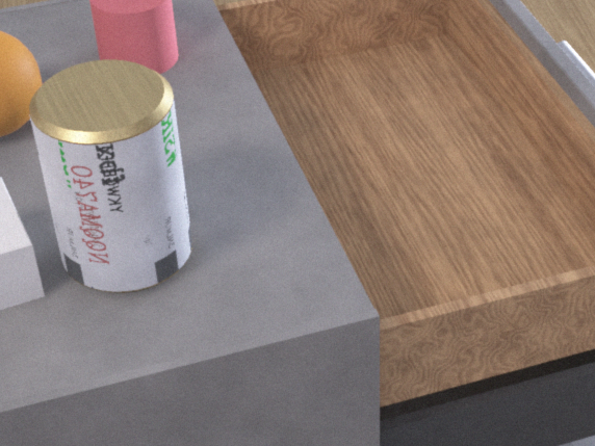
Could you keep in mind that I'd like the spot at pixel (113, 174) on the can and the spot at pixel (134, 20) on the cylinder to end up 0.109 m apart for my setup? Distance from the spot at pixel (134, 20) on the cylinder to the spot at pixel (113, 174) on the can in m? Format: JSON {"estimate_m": 0.221}
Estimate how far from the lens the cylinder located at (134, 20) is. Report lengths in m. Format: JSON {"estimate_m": 0.865}
